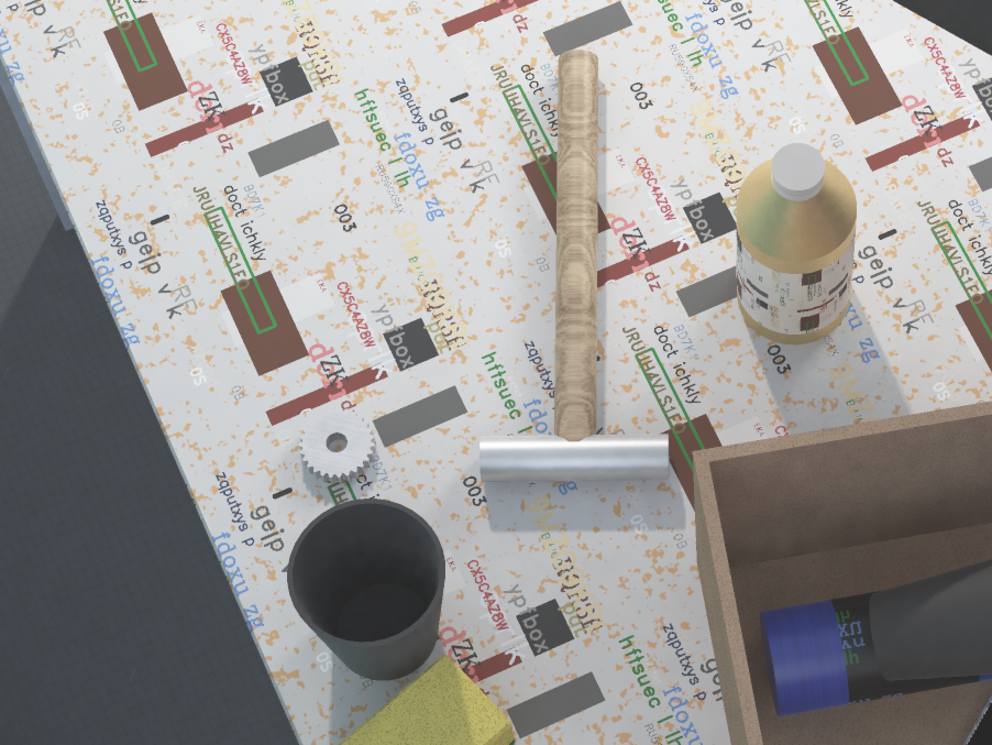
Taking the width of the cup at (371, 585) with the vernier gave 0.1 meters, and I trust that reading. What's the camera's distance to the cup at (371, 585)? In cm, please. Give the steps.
Physical size ≈ 10.0 cm, as given
Edges: (315, 518), (433, 644)
Size in pixels = √((433 − 315)² + (644 − 518)²) = 173 px
Focal length ≈ 3120 px
Distance from the camera = focal length × physical size / size in pixels = 3120 × 10.0 / 173 = 180.3 cm
